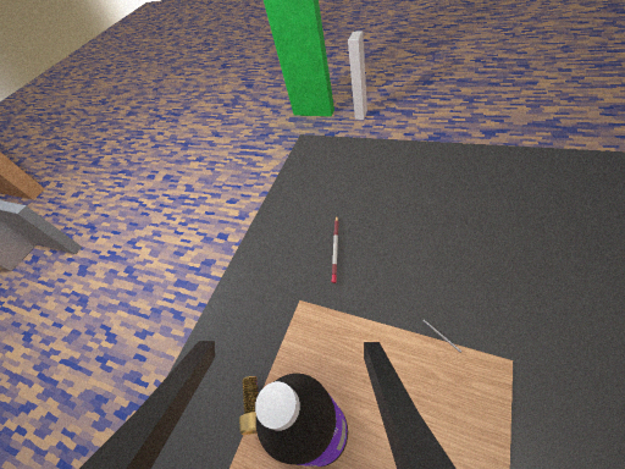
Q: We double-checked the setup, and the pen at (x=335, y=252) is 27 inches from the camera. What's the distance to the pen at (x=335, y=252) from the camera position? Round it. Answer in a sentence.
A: In camera coordinates, the pen at (x=335, y=252) has a depth of 27 inches.
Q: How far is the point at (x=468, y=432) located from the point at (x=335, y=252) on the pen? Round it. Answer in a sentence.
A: The 3D distance between the point at (x=335, y=252) on the pen and the point at (x=468, y=432) comes to 15 inches.
